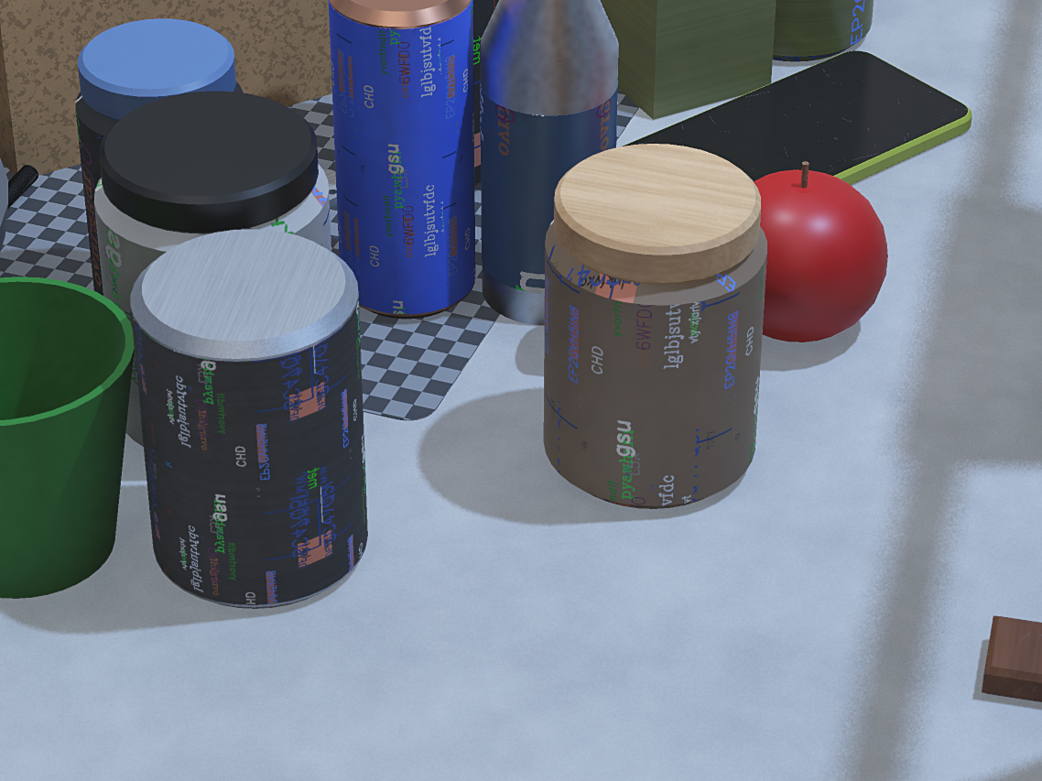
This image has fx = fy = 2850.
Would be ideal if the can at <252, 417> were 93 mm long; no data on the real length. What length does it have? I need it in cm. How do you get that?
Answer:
Depth ≈ 95.4 cm
Edge pixels: (239, 230), (264, 607)
Apparent size = √((264 - 239)² + (607 - 230)²) = 378 px
Real size = depth × apparent size / focal length = 95.4 × 378 / 2850 = 12.7 cm
